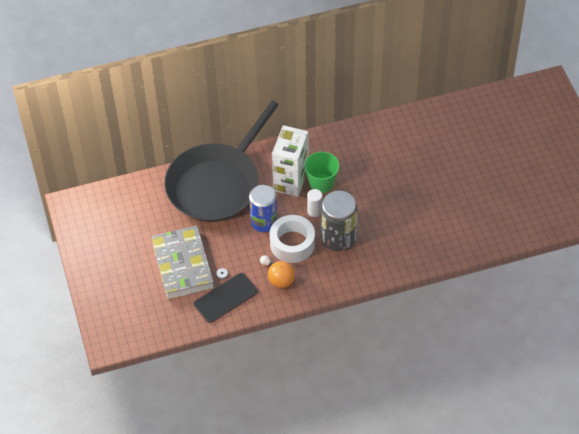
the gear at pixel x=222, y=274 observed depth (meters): 3.77
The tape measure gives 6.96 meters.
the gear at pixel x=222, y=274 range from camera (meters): 6.96
